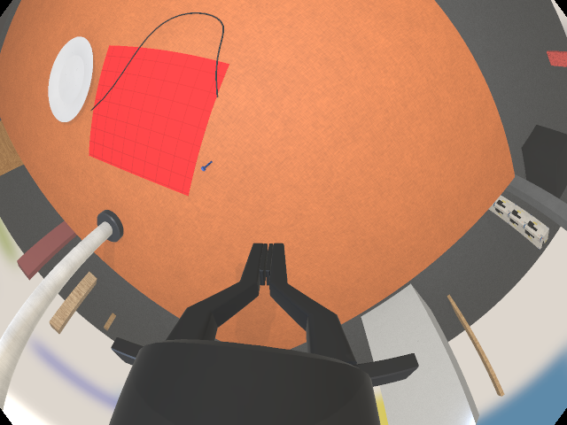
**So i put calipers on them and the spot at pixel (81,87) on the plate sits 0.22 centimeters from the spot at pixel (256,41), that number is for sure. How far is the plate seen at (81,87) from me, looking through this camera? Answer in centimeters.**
It's 27.9 centimeters away.

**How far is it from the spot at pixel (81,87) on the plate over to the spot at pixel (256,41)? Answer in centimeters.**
0.22 centimeters can't be right. It looks like about 43.2 centimeters.

